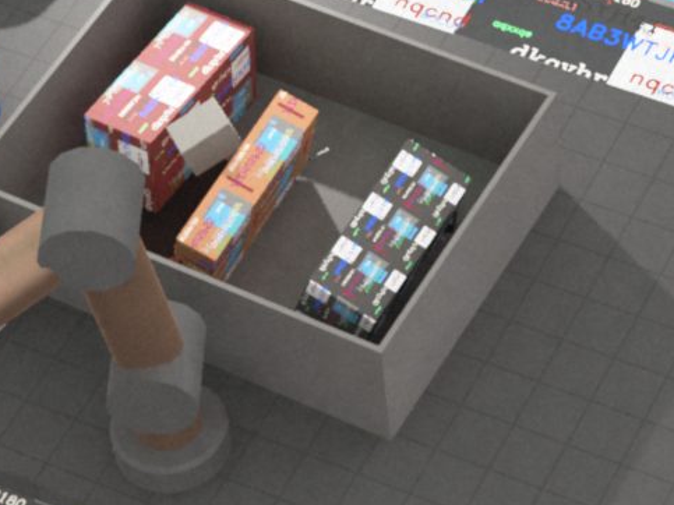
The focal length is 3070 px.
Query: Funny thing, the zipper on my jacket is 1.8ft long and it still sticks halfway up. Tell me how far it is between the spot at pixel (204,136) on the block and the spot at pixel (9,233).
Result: Approx. 1ft.
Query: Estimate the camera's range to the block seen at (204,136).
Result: Approx. 8.4ft.
